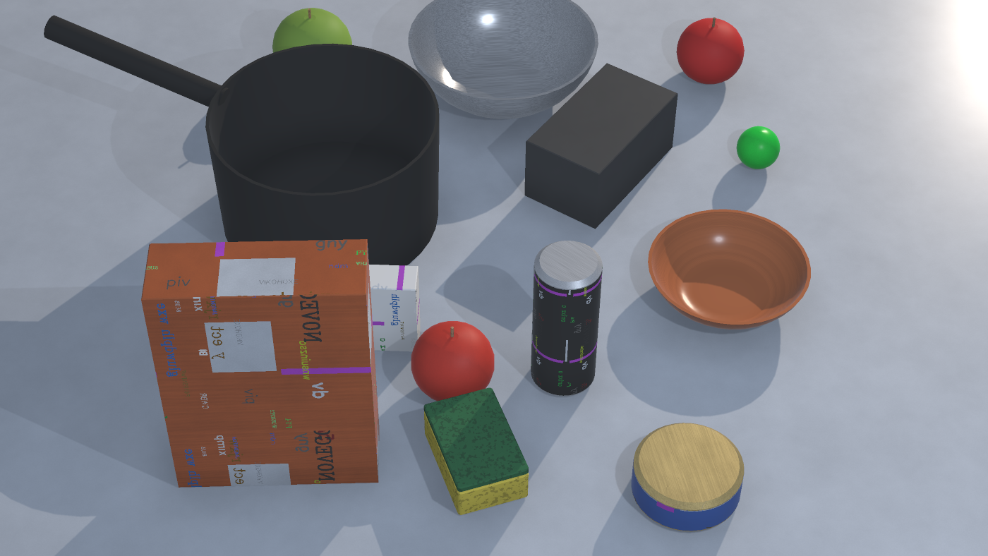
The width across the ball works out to 0.04 m.
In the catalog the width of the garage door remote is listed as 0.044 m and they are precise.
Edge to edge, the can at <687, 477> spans 0.08 m.
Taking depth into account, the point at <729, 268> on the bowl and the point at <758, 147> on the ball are 0.13 m apart.
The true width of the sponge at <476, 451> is 0.06 m.
